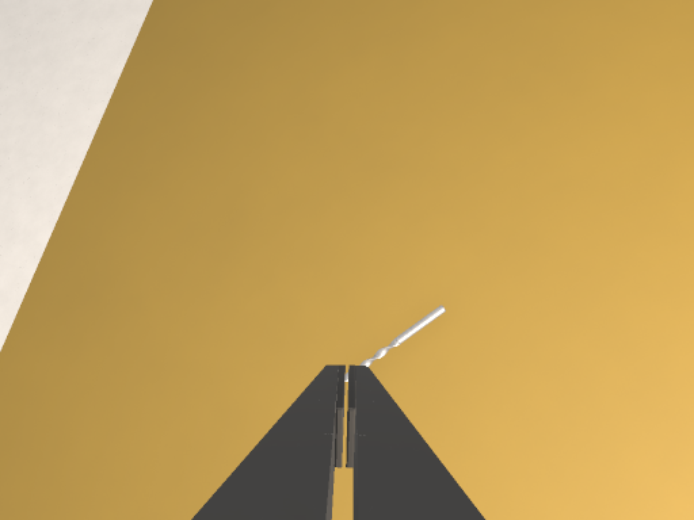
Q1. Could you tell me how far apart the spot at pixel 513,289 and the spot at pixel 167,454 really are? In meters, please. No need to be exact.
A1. About 0.2 metres

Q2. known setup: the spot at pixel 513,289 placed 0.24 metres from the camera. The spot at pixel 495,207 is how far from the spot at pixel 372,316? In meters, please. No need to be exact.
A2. About 0.09 metres

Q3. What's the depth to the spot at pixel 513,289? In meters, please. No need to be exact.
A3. 0.24 metres

